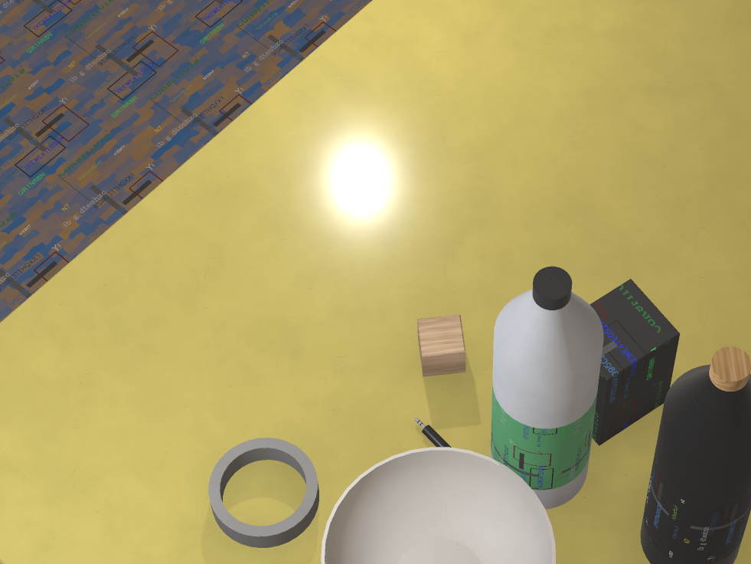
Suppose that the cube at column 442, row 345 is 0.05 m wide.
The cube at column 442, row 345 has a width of 0.05 m.
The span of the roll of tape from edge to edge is 0.12 m.
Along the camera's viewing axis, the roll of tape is 2.13 m out.
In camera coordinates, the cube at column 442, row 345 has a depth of 2.17 m.
